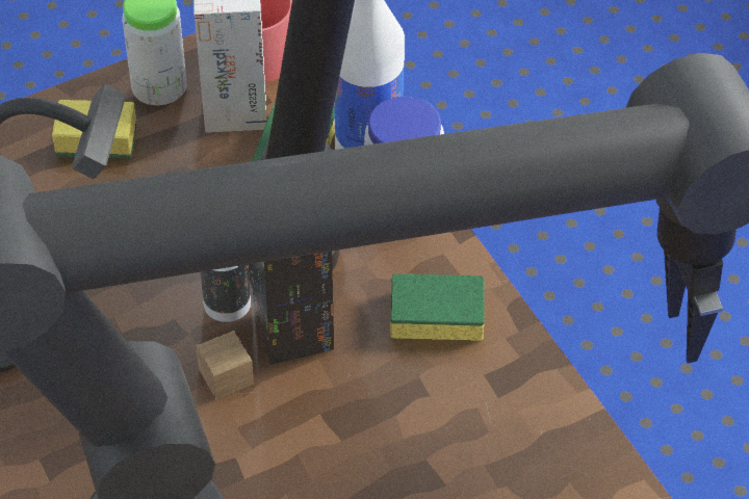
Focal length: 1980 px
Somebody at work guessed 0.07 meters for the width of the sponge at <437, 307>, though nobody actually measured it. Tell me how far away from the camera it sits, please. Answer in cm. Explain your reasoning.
True size: about 9.6 cm
Edges: (392, 305), (483, 308)
Size in the image = sqrt((483 - 392)^2 + (308 - 305)^2) = 91 px
Depth = focal length * true size / size in the image = 1980 * 9.6 / 91 = 208.9 cm
